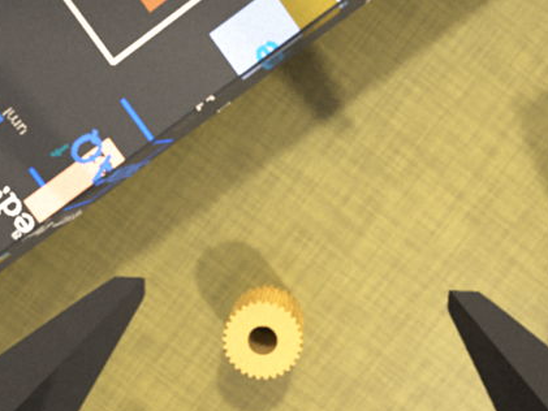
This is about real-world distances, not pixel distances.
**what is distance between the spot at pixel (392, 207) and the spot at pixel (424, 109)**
1.3 inches

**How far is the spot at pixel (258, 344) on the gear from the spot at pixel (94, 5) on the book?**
4.3 inches

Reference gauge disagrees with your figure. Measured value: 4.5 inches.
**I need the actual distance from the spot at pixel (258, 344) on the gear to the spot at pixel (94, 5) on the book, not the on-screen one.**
4.5 inches

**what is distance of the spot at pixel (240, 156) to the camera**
8.1 inches

